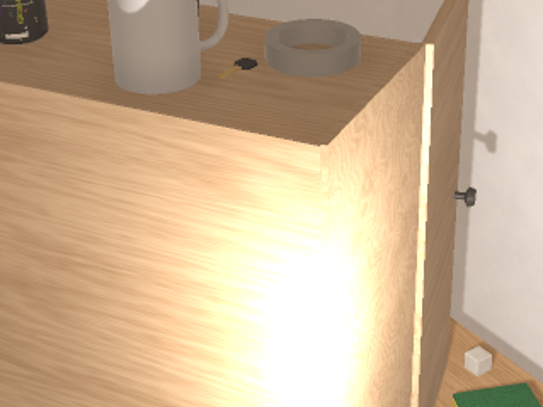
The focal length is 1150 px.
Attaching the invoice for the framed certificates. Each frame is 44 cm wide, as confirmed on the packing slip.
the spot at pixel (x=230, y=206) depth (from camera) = 111.1 cm.
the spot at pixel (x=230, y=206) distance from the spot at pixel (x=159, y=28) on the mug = 18.6 cm.
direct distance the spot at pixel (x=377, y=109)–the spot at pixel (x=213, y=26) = 25.8 cm.
